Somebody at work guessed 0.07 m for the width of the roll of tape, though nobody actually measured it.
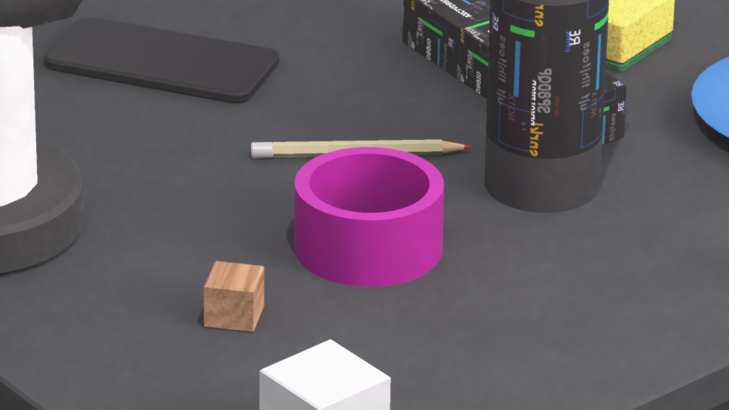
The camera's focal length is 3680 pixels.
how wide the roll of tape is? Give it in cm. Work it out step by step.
Distance ≈ 230.3 cm
Opposite edges: (295, 216), (443, 217)
Span in the image = √((443 − 295)² + (217 − 216)²) = 148 px
Physical span = distance × span in the image / focal length = 230.3 × 148 / 3680 = 9.3 cm
